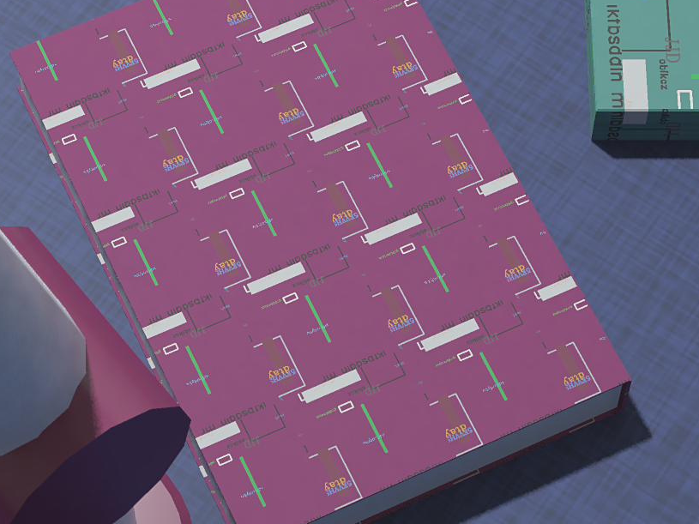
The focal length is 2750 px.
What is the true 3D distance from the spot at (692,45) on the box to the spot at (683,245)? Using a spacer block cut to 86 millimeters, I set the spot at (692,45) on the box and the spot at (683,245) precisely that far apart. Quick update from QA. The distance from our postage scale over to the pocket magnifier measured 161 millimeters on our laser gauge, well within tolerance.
86 millimeters
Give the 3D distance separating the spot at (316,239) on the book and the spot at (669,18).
185 millimeters
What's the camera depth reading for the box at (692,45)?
1165 millimeters
